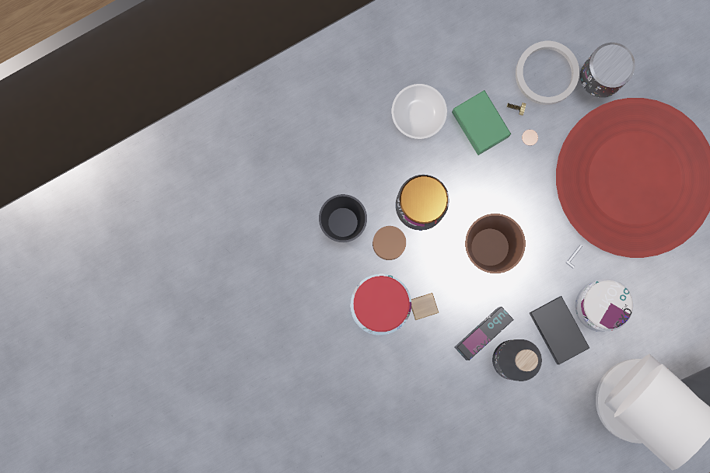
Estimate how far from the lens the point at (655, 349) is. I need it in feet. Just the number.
9.5
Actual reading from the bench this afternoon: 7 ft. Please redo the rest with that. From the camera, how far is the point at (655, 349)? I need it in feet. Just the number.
7
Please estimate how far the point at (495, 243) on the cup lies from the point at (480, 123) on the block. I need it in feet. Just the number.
0.4
